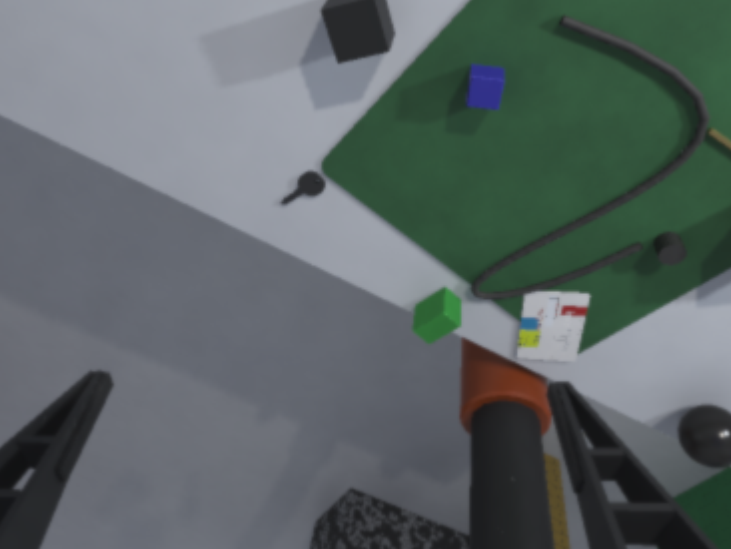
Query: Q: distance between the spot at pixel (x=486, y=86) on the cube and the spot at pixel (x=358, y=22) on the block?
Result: Approximately 9.2 cm.
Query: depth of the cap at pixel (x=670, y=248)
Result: About 44.5 cm from the camera.
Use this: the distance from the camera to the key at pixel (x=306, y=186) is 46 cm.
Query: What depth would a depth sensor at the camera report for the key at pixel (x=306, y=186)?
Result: 46 cm.
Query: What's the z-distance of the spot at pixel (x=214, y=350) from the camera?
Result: 186.8 cm.
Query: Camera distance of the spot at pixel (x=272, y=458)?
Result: The camera is 222.3 cm from the spot at pixel (x=272, y=458).
